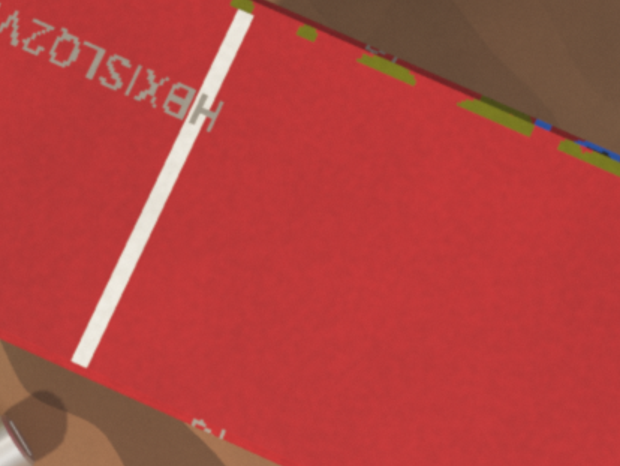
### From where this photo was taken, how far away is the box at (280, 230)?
around 14 centimetres

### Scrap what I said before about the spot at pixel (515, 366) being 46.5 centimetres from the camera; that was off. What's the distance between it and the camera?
around 13.8 centimetres

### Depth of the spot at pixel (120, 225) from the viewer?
around 14.1 centimetres

